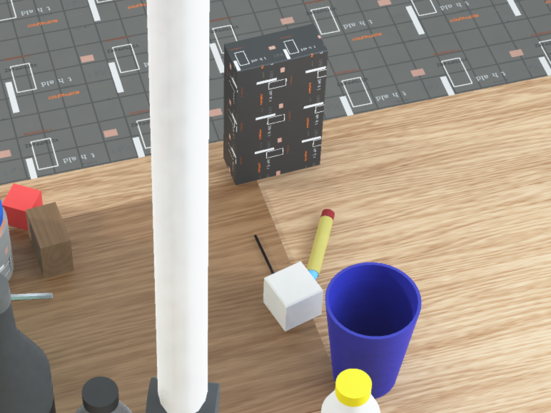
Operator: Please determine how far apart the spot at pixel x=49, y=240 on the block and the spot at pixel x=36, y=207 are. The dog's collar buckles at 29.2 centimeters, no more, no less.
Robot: 4.3 centimeters
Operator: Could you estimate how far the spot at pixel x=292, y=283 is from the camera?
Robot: 166.3 centimeters
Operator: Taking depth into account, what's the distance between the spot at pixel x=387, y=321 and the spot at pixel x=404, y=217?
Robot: 17.6 centimeters
